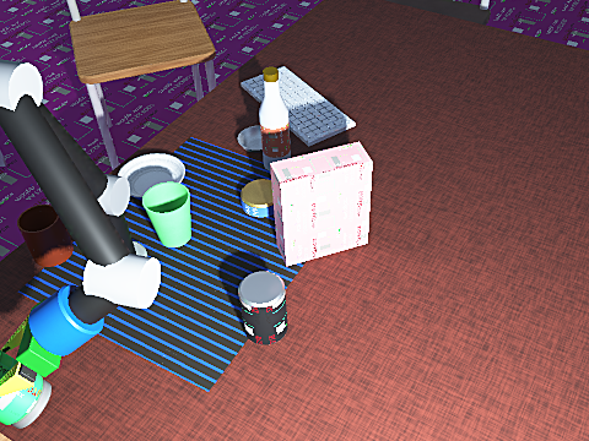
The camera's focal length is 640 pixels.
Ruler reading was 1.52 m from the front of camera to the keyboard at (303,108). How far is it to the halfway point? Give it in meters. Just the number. 0.76
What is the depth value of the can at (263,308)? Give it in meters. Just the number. 0.996
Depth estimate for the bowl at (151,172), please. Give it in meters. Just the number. 1.393
